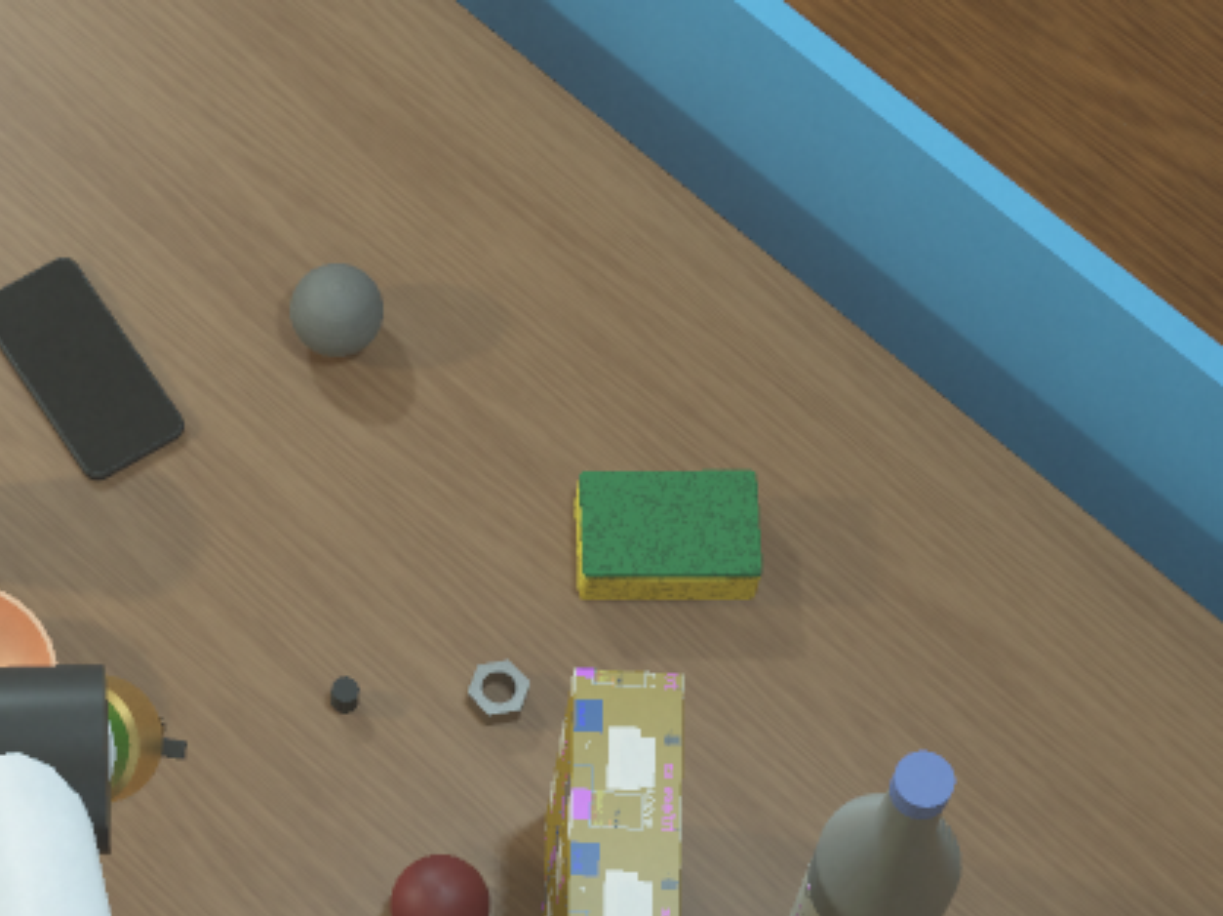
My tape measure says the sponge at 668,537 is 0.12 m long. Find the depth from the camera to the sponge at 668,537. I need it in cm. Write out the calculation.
Real size = 12.0 cm (given)
Edges: (577, 535), (759, 535)
Apparent size = 759 - 577 = 182 px
Focal length: about 3830 px
Depth = focal length * real size / apparent size = 3830 * 12.0 / 182 = 252.5 cm
